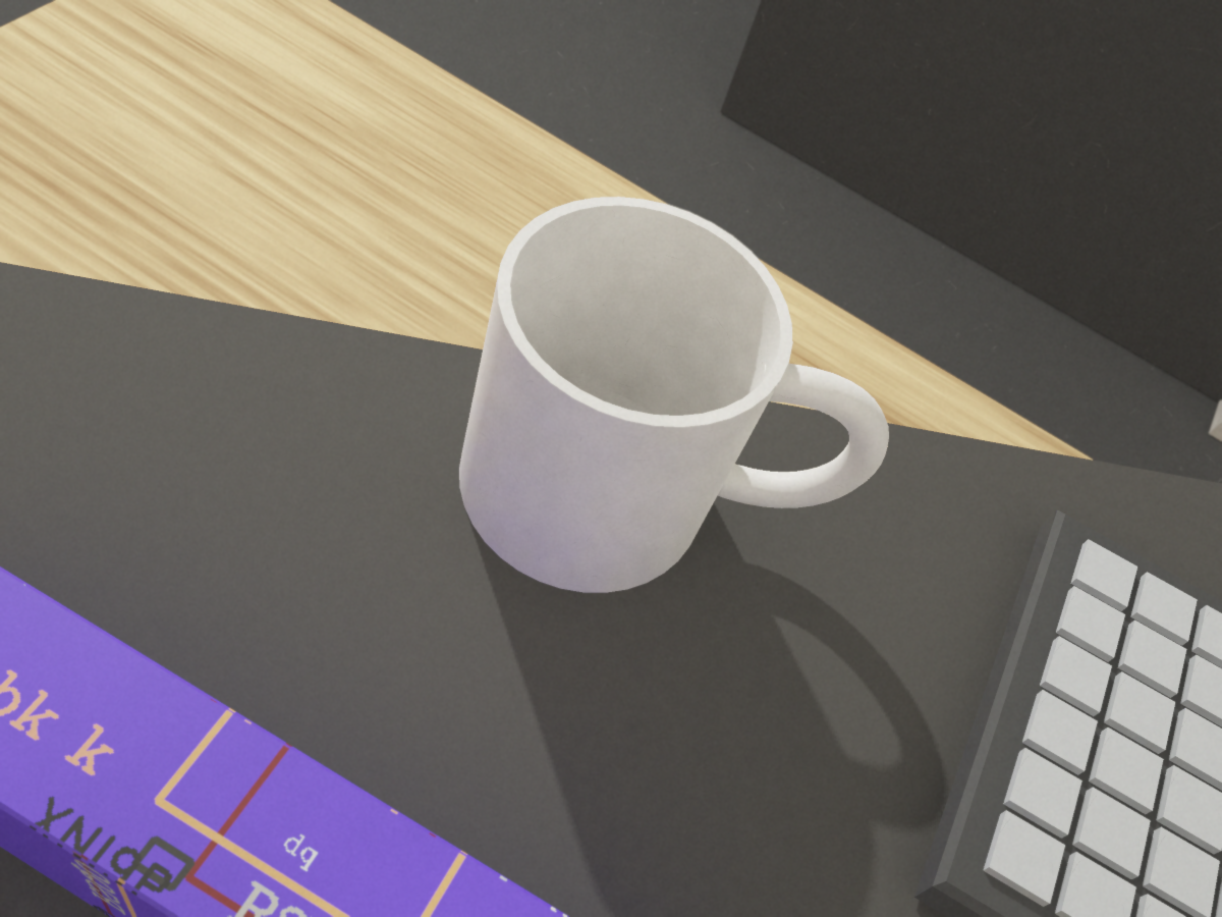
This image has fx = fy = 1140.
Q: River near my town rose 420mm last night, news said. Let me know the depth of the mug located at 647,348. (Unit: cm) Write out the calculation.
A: Physical span ≈ 9.4 cm
Edge pixels: (461, 456), (788, 312)
Apparent span = √((788 - 461)² + (456 - 312)²) = 357 px
Depth = focal length × physical span / apparent span = 1140 × 9.4 / 357 = 30.0 cm
